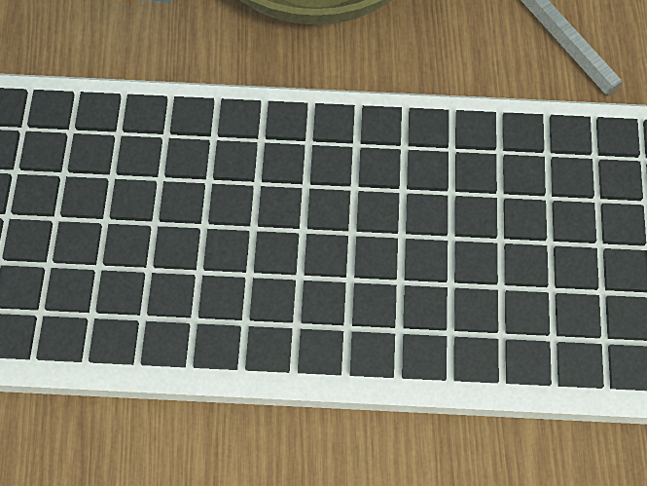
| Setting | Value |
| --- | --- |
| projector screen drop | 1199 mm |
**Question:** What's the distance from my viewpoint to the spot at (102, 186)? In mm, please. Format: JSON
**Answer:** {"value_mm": 404}

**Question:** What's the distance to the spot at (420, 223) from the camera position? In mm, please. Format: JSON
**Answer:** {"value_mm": 398}

